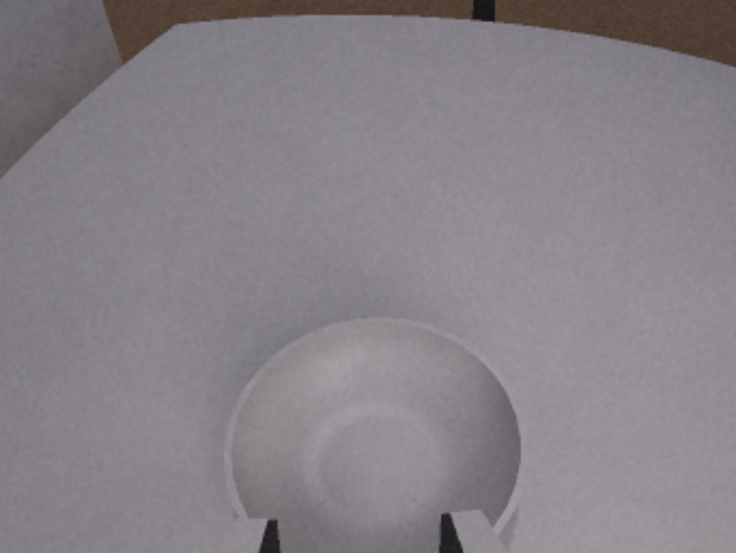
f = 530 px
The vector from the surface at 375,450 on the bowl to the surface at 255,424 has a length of 50 millimetres.
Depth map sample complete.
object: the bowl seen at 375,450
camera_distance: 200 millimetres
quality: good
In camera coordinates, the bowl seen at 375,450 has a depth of 200 millimetres.
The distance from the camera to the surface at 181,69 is 482 millimetres.
